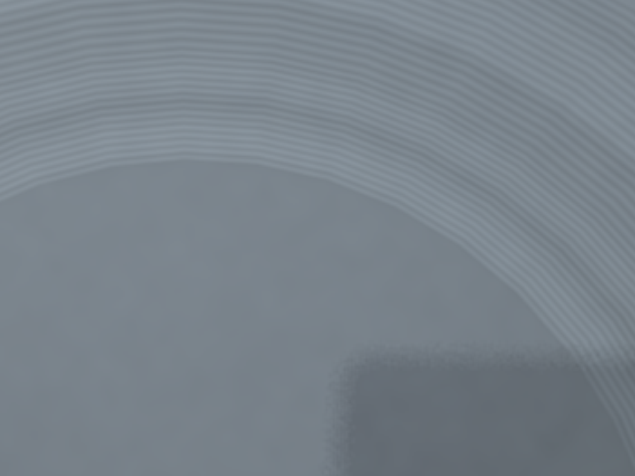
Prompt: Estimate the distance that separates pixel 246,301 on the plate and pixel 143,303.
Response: My estimate is 18 mm.

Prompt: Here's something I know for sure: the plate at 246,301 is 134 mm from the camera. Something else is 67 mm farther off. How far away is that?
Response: Going by the figure you gave, it's 201 mm.

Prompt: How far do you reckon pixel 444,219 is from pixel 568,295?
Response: I get 25 mm.

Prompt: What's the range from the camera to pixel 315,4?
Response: The camera is 147 mm from pixel 315,4.

